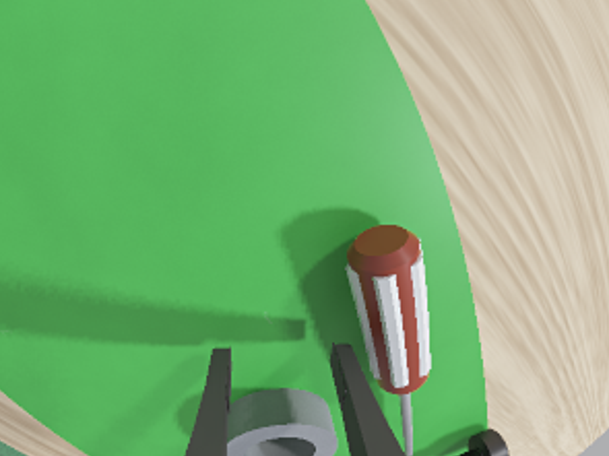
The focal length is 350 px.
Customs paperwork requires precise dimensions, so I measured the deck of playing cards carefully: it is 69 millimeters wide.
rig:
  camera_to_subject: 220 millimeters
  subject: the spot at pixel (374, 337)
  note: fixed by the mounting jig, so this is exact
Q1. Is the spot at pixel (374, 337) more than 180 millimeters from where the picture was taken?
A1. Yes

